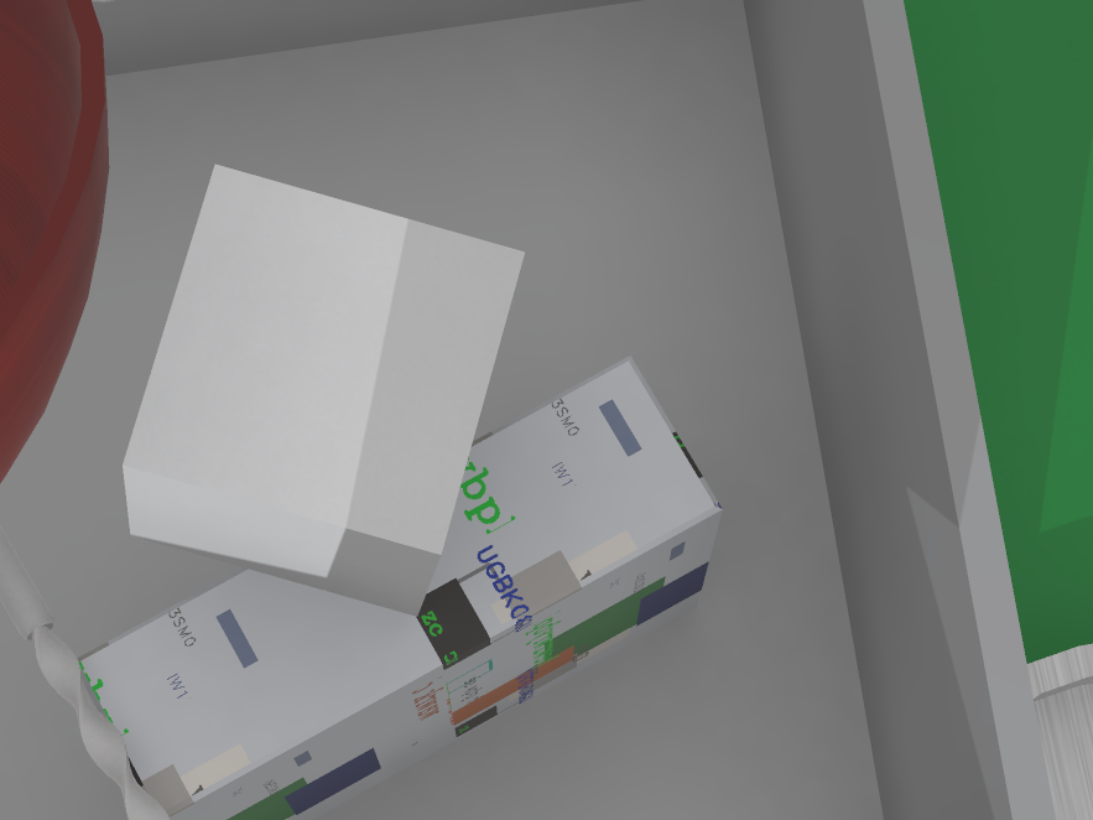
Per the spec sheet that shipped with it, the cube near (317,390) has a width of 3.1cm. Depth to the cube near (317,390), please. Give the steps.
True size ≈ 3.1 cm (given)
Edge pixels: (159, 345), (473, 435)
Apparent size = √((473 − 159)² + (435 − 345)²) = 327 px
Focal length ≈ 2890 px
Distance = focal length × true size / apparent size = 2890 × 3.1 / 327 = 27.4 cm
